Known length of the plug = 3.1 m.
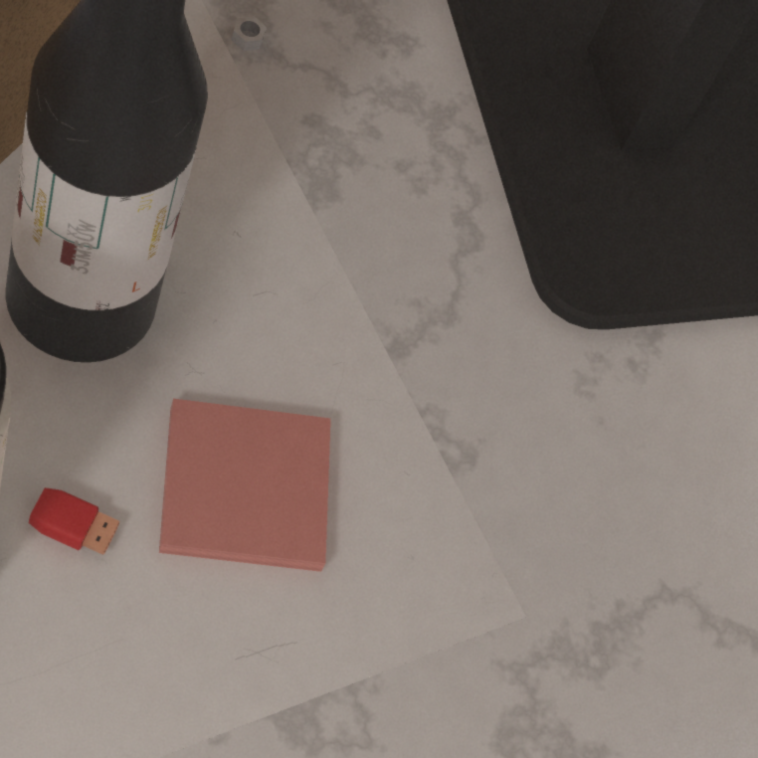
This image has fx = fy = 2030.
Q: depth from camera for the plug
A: 74.7 cm.
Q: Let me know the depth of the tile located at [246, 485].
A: 76.9 cm.
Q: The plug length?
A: About 3.1 cm, going by the photo. Is 3.1 m a typo?
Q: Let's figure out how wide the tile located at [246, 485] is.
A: 6.2 cm.
